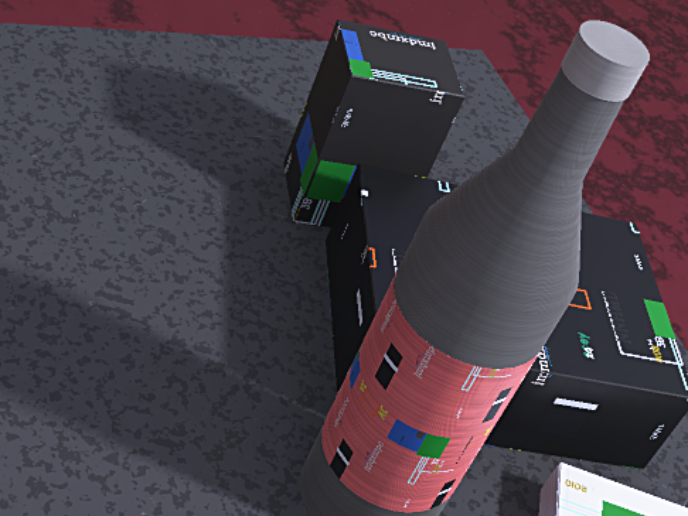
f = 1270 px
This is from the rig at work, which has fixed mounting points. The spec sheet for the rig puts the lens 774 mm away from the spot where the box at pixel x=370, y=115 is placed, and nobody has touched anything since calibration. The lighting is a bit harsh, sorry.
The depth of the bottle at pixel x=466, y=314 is 543 mm.
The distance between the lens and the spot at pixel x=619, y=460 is 756 mm.
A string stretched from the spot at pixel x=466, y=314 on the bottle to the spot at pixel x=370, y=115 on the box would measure 259 mm.
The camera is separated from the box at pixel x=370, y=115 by 774 mm.
